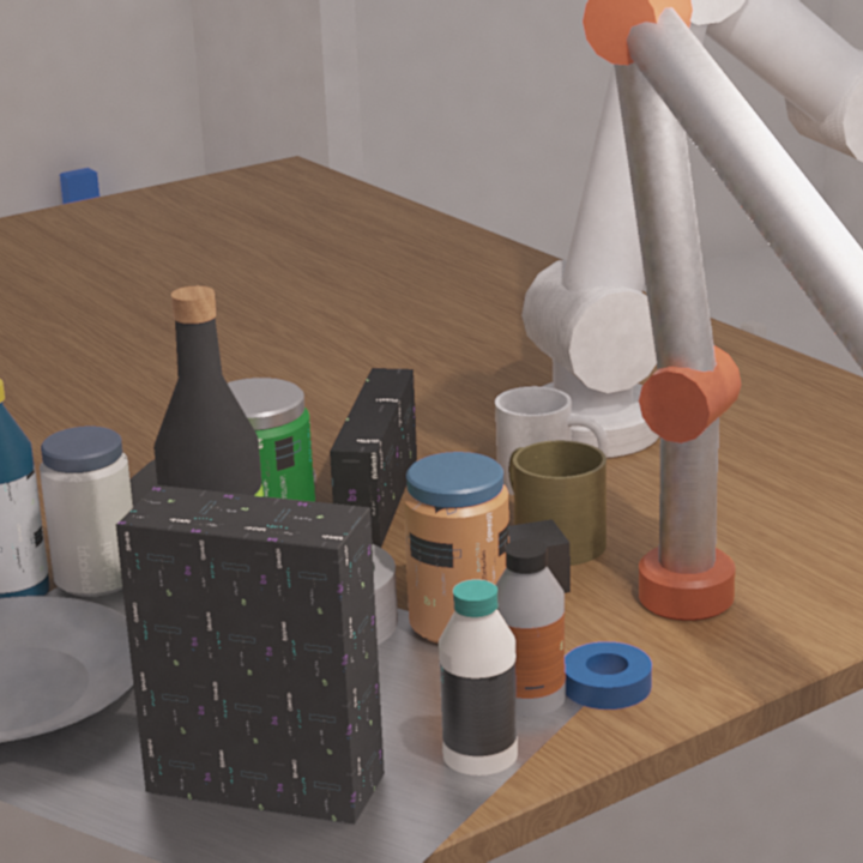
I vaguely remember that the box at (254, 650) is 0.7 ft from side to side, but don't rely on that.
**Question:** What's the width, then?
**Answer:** 0.5 ft

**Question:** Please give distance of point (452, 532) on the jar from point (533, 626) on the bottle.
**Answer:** 0.4 ft

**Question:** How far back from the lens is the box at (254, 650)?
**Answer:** 4.1 ft

